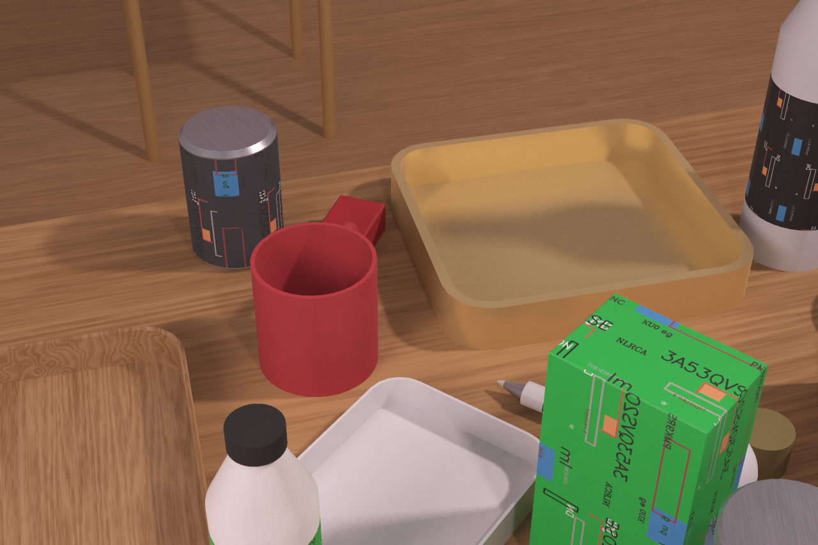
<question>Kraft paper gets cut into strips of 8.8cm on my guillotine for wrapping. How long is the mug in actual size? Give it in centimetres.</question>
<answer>about 12.2 centimeters</answer>
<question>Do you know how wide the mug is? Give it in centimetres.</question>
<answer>about 8.3 centimeters</answer>
